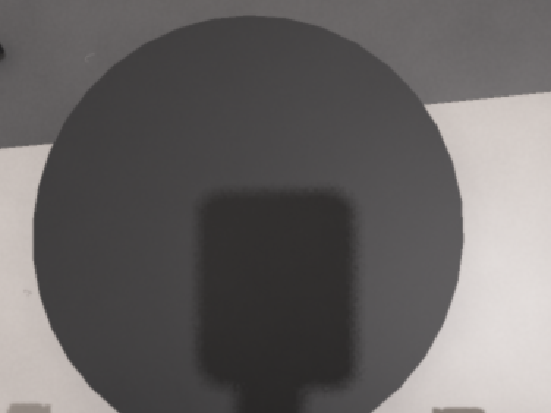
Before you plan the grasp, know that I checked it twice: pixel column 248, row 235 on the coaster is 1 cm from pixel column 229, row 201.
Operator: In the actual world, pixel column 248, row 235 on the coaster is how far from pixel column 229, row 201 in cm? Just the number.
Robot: 1
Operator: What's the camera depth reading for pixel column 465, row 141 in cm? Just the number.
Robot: 19
